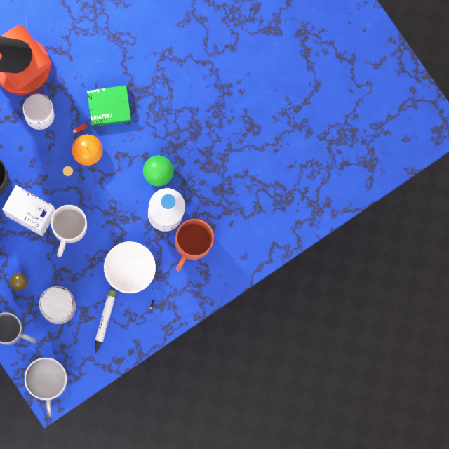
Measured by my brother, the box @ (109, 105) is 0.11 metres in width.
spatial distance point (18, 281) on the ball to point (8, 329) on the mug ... 0.14 metres
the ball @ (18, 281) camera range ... 6.3 metres
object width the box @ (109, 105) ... 0.11 metres
